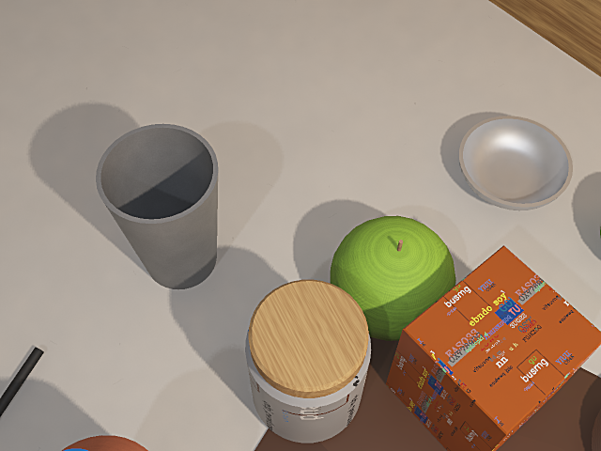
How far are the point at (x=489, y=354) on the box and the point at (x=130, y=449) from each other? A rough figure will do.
Roughly 19 cm.
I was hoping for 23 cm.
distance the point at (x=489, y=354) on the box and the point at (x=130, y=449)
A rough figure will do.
Around 19 cm.
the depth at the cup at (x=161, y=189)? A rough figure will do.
Approximately 51 cm.
